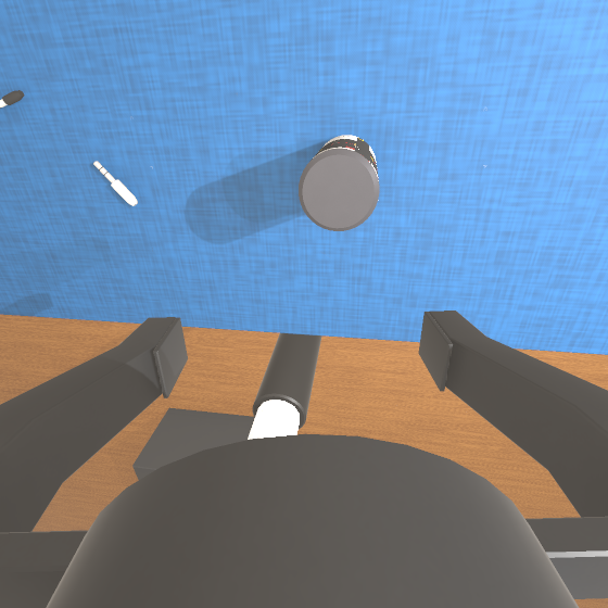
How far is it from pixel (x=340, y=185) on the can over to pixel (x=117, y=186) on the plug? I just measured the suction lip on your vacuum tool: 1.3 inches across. 11.8 inches
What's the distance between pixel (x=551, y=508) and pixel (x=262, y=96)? 95.6 inches
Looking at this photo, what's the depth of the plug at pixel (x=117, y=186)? 16.9 inches
